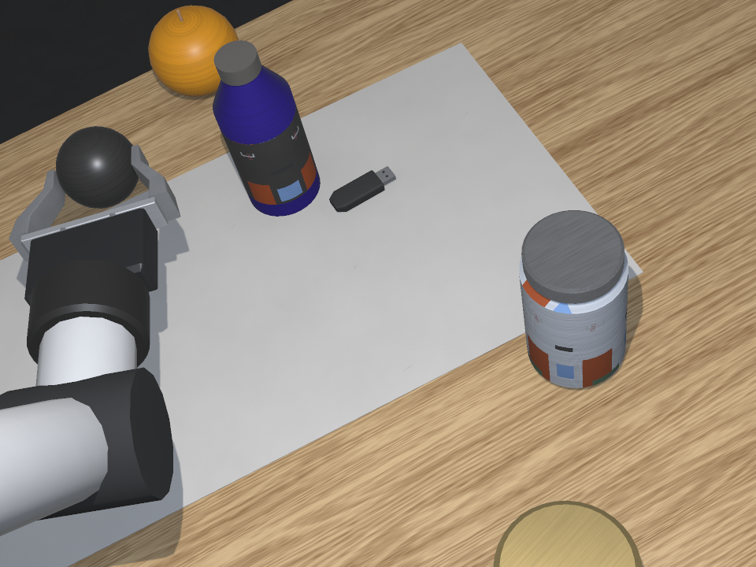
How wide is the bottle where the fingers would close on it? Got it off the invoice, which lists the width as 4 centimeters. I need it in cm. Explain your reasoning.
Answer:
Real span ~ 4.0 cm (your figure)
So the width is 4.0 cm.
